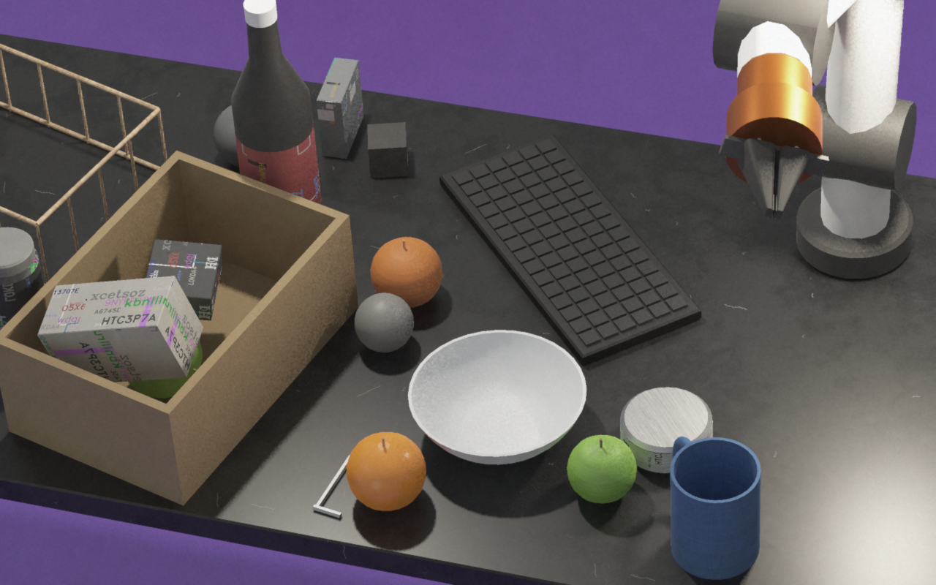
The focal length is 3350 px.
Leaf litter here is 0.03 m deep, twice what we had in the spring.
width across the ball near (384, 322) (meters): 0.06
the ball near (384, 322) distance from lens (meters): 3.18
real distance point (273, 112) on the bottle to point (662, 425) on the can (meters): 0.48
